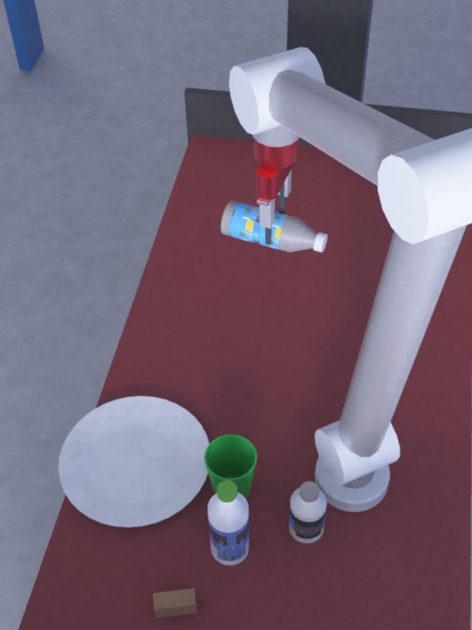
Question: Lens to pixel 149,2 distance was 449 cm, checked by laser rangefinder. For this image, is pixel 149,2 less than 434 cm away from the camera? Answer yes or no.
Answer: No.

